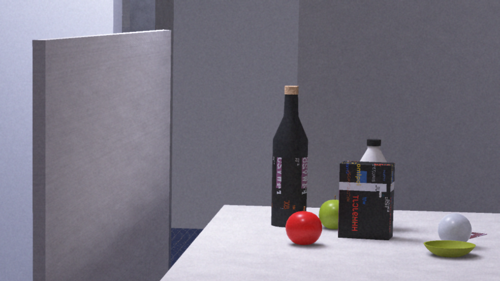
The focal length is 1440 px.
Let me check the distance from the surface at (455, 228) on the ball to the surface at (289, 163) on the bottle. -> approx. 0.41 metres
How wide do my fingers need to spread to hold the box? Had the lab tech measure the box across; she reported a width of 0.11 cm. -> About 0.11 metres, going by the photo. Is 0.11 cm a typo?
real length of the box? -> approx. 0.16 metres
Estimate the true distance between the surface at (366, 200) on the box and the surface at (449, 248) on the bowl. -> approx. 0.27 metres
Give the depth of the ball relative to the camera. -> approx. 2.83 metres
